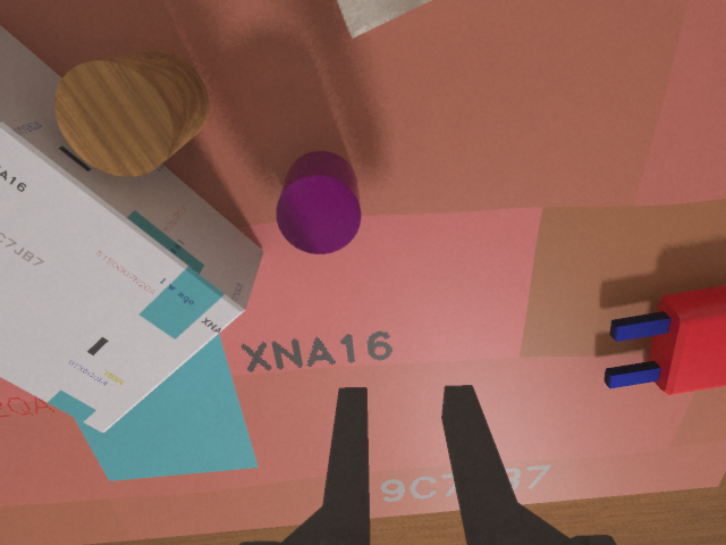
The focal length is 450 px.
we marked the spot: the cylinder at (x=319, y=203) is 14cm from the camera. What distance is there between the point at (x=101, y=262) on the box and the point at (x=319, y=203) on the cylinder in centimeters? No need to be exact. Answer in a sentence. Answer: It comes to 7cm.
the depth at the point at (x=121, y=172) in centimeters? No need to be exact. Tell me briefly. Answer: 12cm from the camera.
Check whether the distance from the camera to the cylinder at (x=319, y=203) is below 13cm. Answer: no
